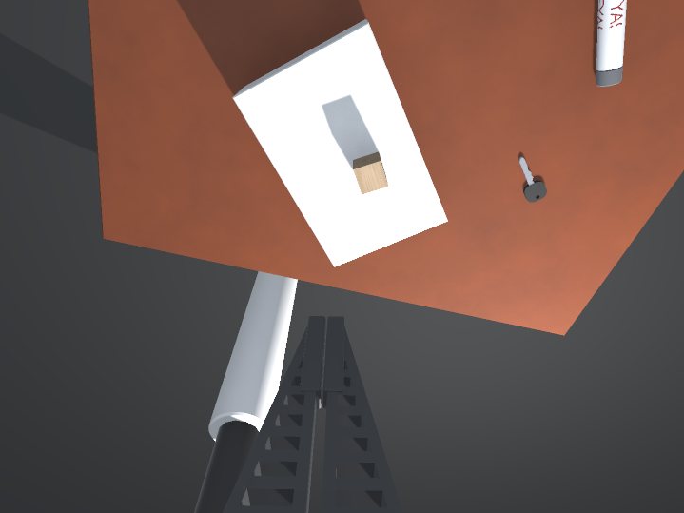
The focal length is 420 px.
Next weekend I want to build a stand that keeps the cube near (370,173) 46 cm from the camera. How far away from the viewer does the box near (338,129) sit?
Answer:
34 cm
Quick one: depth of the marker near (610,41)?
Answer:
33.3 cm
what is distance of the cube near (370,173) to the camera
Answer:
33.6 cm
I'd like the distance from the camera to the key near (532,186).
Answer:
41.4 cm
